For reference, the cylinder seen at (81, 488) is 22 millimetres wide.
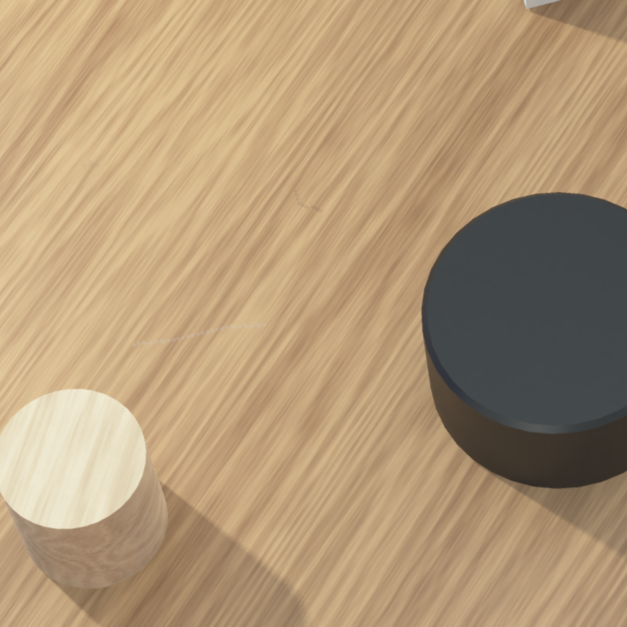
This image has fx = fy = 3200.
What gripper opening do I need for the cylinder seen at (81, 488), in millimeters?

No need to estimate: it's 22 millimetres.

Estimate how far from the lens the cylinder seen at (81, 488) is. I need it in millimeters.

471 millimetres from the camera.

